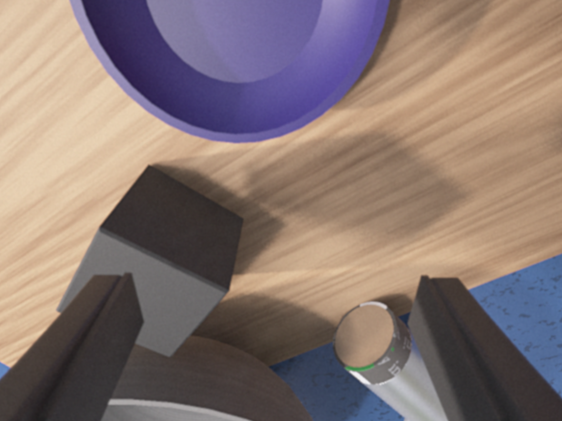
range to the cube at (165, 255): 10.2 cm
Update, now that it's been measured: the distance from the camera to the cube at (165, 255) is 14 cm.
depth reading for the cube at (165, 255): 14 cm
